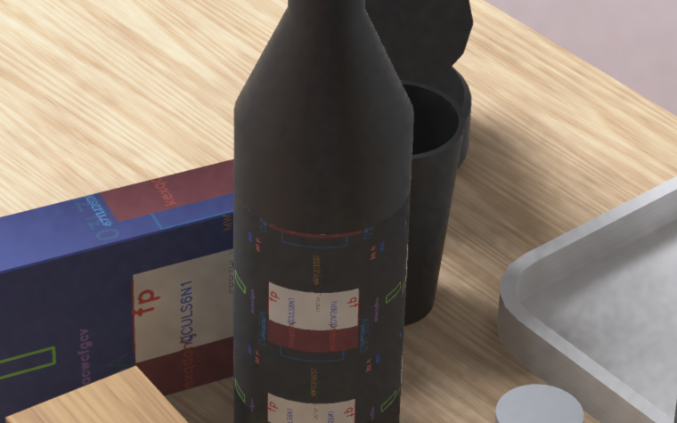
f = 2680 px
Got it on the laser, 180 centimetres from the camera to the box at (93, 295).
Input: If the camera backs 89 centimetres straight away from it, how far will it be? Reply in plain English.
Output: That comes to 269 centimetres.
